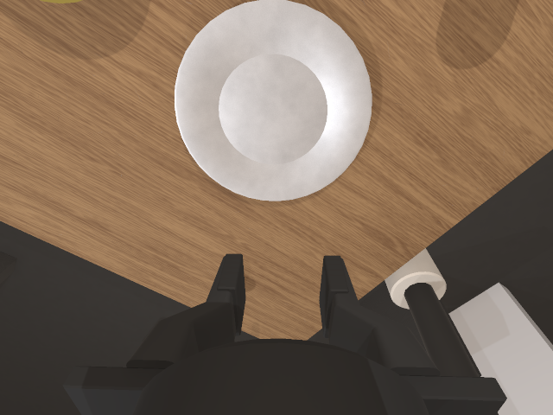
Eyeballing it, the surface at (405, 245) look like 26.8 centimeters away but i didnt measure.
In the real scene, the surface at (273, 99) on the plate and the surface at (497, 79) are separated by 25.7 centimeters, point to point.
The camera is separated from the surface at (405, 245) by 47.8 centimeters.
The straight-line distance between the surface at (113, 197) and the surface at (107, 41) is 21 centimeters.
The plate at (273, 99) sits 36.2 centimeters from the camera.
